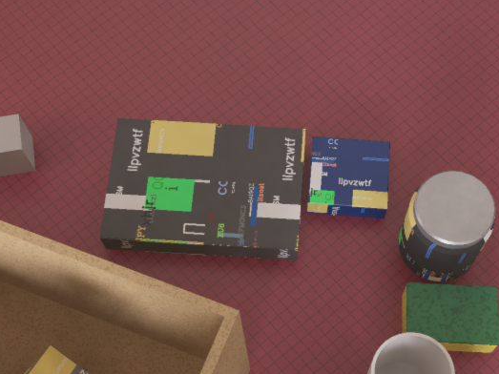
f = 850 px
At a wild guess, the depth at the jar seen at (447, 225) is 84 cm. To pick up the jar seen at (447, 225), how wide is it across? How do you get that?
Distance from the camera ≈ 85.3 cm
Endpoints: (409, 207), (484, 244)
Size in the image = √((484 - 409)² + (244 - 207)²) = 84 px
Real size = distance from the camera × size in the image / focal length = 85.3 × 84 / 850 = 8.4 cm
